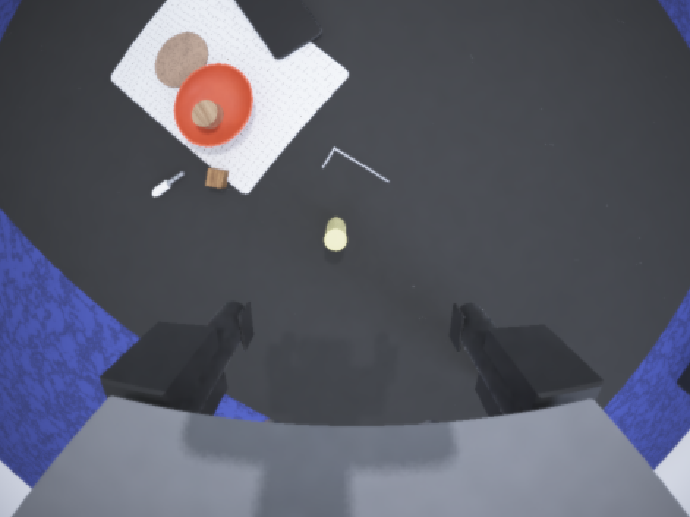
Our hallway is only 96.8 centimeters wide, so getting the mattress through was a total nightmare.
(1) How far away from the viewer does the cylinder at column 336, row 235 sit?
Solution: Depth: 36.3 centimeters.
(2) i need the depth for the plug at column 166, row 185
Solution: Looks like 40.6 centimeters.
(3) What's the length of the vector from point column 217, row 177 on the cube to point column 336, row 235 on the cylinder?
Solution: Somewhere around 17.5 centimeters.
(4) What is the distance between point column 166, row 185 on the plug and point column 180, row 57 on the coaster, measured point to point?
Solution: Around 18.2 centimeters, point to point.
